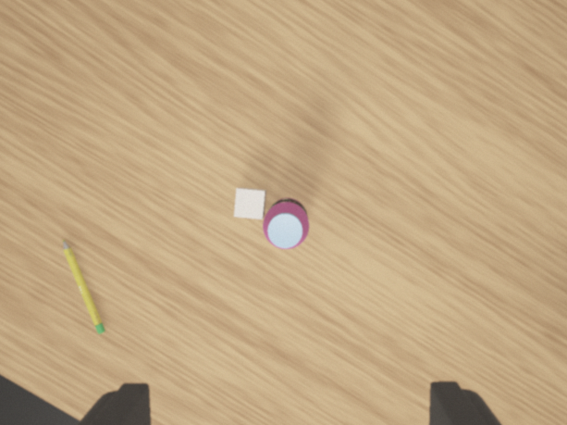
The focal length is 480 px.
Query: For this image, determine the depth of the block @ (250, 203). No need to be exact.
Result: 50 cm.
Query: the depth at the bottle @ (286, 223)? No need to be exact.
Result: 42 cm.
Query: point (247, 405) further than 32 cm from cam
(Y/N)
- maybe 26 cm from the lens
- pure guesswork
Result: Y.
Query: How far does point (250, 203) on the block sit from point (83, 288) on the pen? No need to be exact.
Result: 21 cm.
